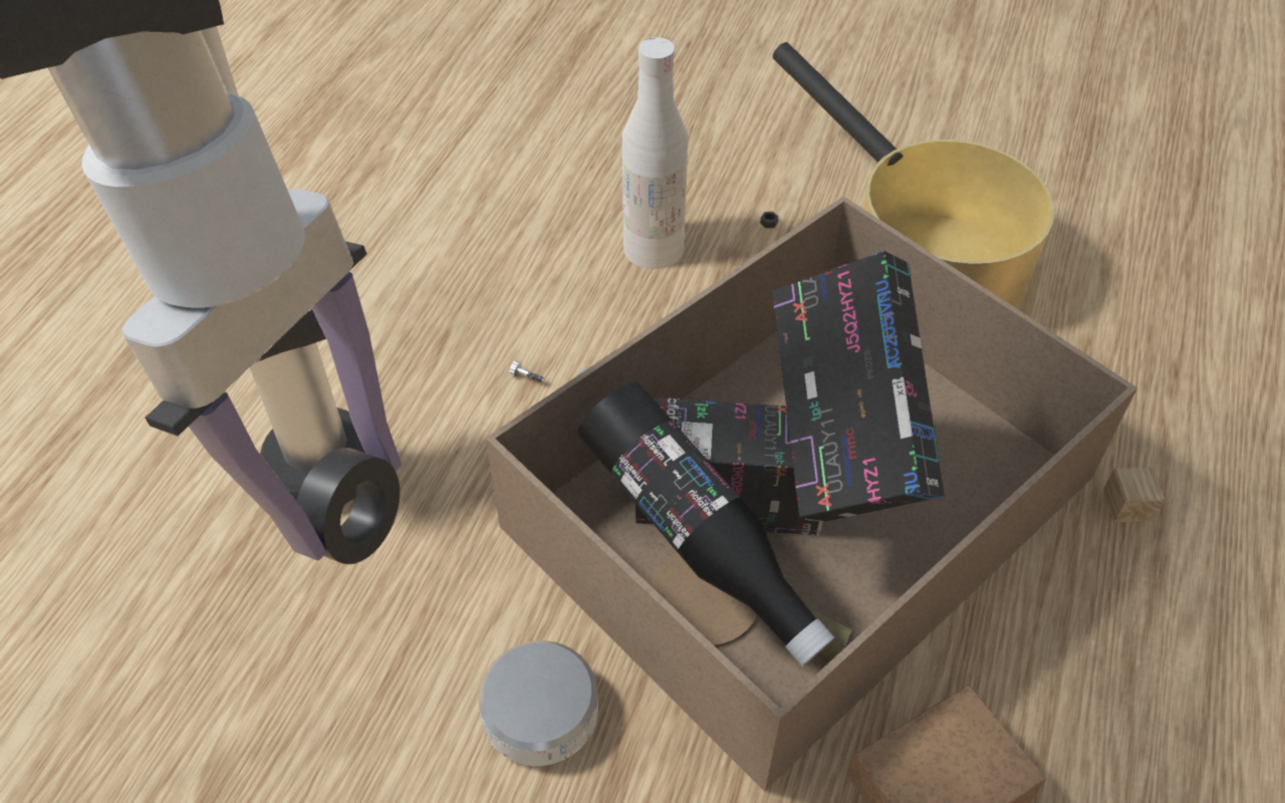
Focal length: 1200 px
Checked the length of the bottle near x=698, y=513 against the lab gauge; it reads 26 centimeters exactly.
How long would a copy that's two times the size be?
52 centimeters
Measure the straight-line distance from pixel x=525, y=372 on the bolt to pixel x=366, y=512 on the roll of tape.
53.2 centimeters
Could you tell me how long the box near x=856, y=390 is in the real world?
20.3 centimeters
